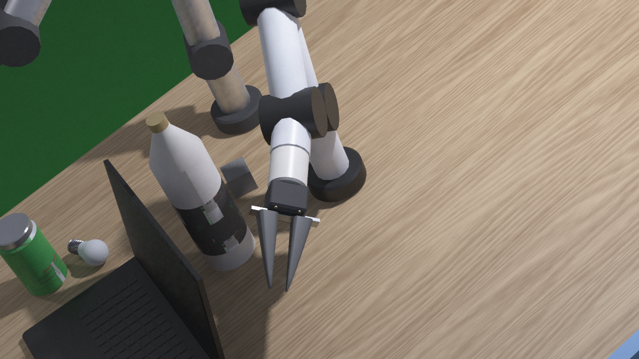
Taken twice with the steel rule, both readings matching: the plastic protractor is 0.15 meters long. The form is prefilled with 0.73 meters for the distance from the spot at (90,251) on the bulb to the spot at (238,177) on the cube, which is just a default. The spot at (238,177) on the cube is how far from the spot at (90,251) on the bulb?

~0.28 meters

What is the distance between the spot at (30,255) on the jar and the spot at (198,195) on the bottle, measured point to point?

~0.34 meters

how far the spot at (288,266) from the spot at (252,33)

~0.82 meters

